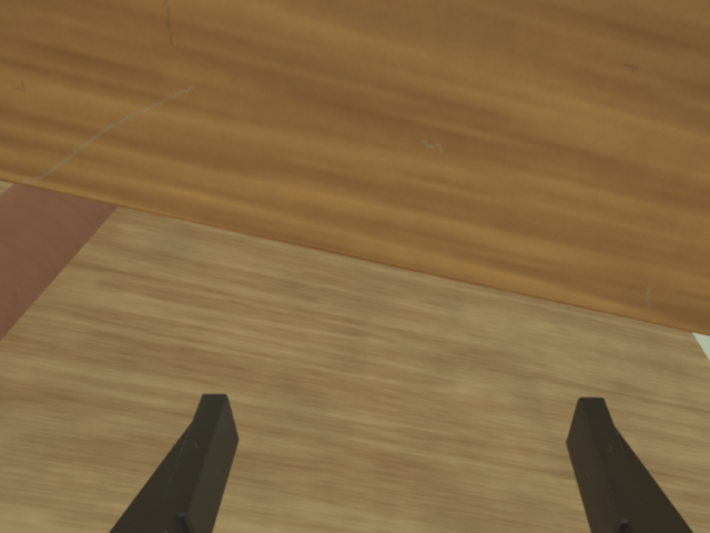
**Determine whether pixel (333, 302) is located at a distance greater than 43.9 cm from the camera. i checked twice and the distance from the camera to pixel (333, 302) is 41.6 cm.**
Nope.

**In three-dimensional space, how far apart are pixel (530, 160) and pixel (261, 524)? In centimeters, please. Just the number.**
24.2

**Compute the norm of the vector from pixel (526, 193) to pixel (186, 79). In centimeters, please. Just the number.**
5.8

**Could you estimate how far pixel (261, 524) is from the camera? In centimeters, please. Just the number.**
27.2

